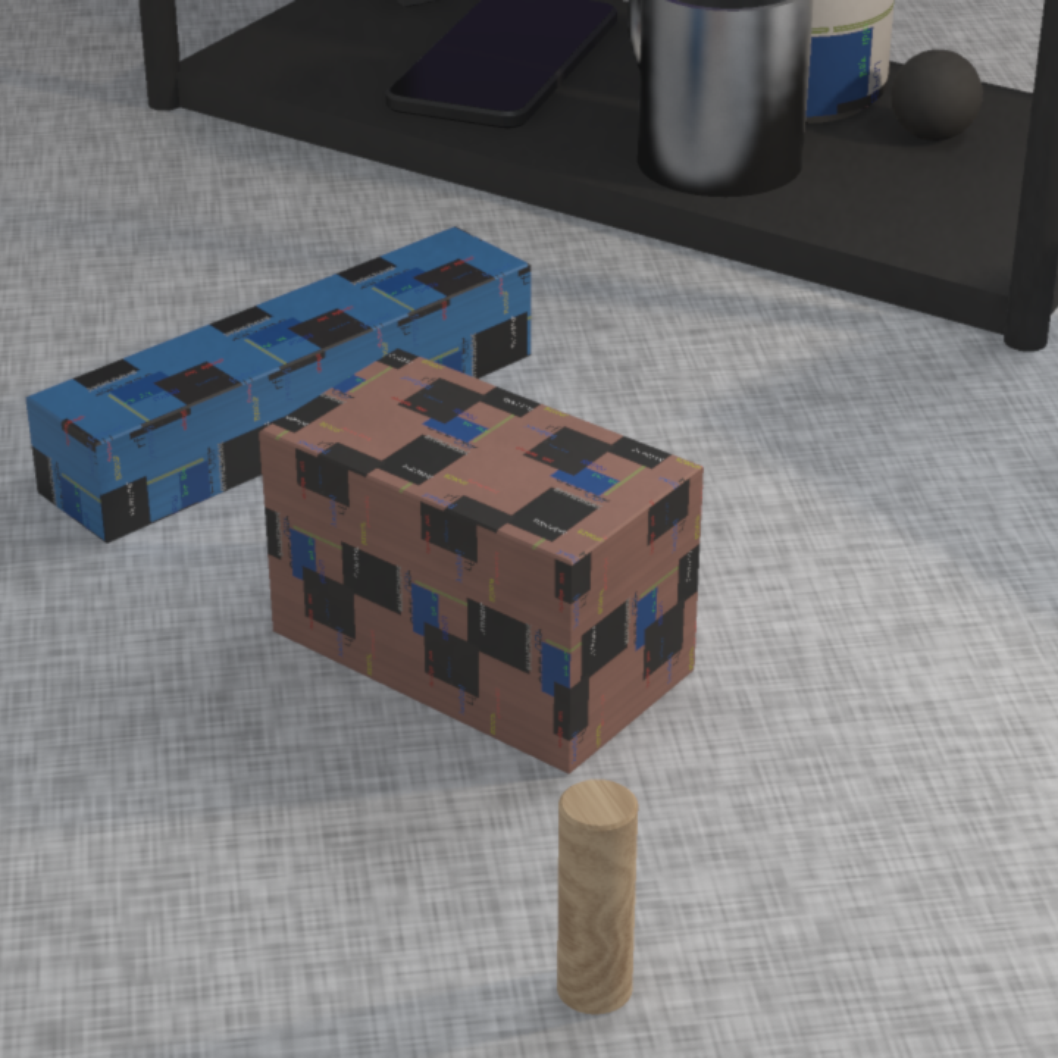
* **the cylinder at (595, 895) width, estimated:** 2 cm
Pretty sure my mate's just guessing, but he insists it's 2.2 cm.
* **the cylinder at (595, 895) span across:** 2 cm
